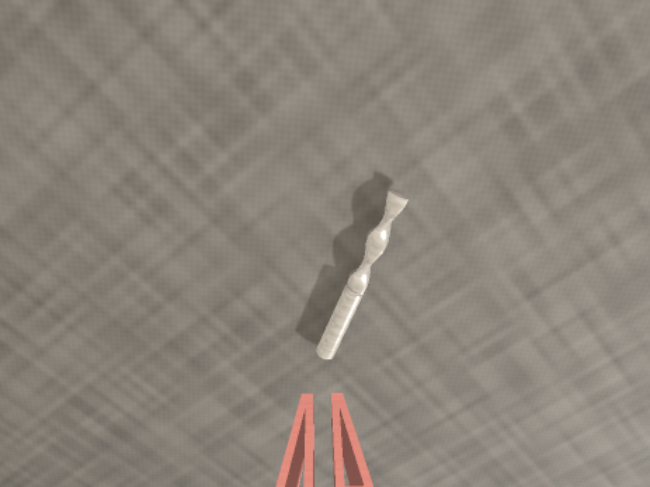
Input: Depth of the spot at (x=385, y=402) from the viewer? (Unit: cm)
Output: About 23 centimeters
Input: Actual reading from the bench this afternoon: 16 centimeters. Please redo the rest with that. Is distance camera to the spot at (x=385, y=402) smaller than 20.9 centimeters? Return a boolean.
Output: True
